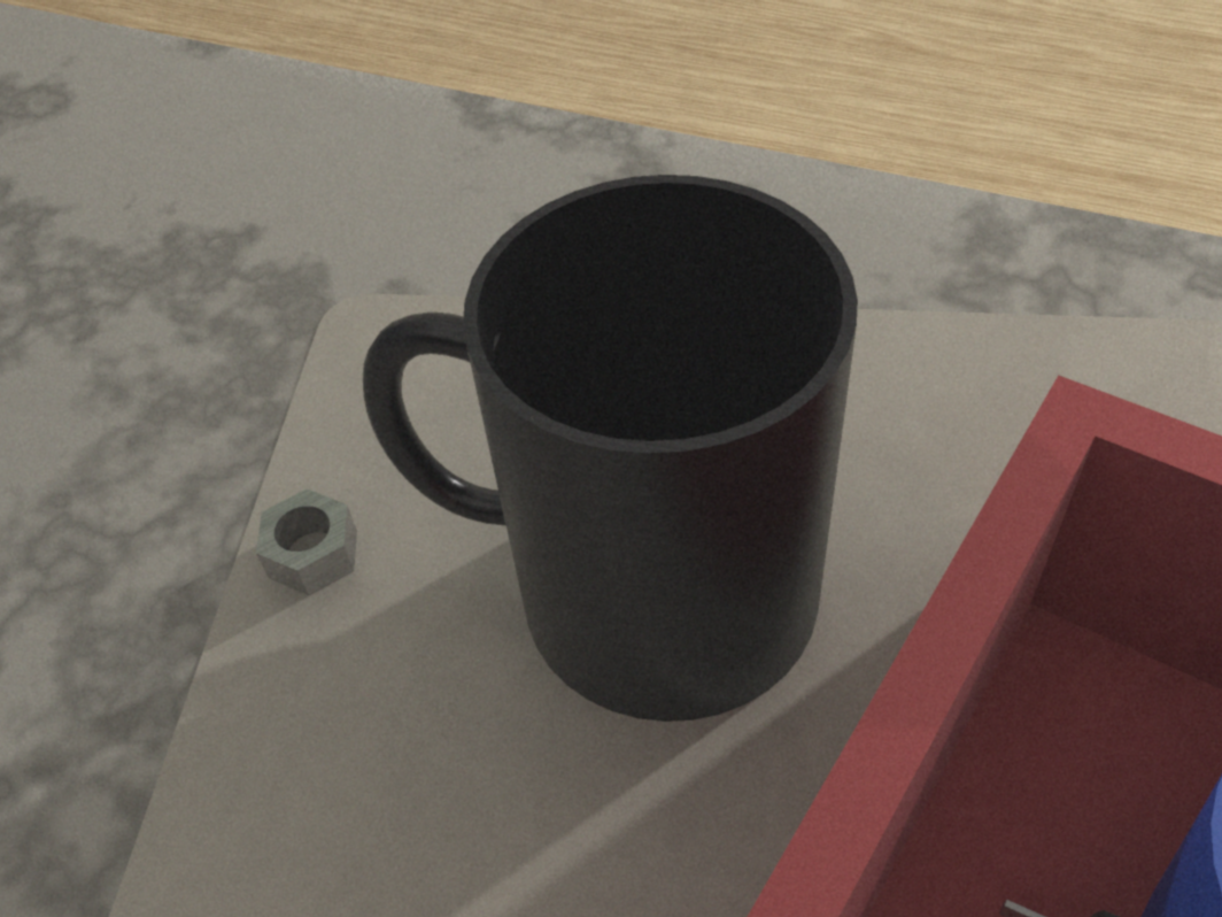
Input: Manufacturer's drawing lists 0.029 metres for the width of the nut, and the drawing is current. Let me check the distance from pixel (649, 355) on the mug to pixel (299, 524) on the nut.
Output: 0.121 metres
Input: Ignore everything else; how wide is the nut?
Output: 0.029 metres
